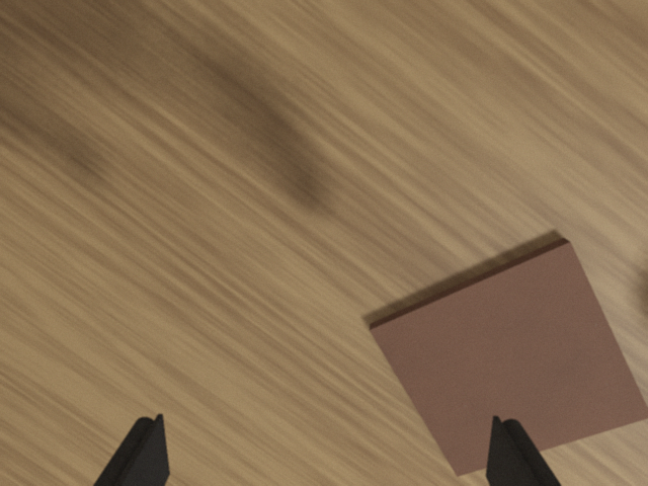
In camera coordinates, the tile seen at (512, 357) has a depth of 22 centimeters.
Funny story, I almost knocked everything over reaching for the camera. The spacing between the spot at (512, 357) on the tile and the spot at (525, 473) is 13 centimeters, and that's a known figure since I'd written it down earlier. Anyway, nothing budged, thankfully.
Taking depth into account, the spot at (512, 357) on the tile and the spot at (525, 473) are 13 centimeters apart.
